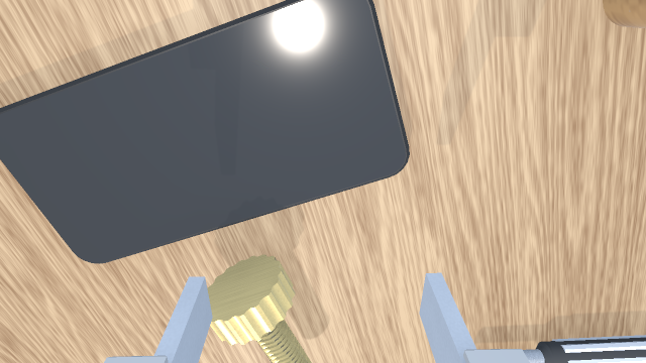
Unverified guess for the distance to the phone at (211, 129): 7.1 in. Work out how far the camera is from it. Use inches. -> Roughly 5.5 in from the viewpoint.
